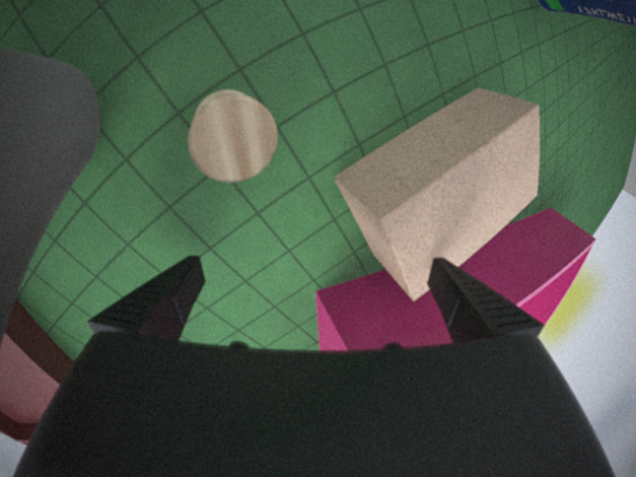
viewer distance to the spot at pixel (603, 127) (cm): 21.6
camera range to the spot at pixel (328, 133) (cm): 11.4
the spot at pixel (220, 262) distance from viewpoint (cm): 12.9
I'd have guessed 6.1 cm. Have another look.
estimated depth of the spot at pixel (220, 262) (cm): 12.9
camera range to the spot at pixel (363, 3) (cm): 8.6
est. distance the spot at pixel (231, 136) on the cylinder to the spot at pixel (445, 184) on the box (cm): 7.6
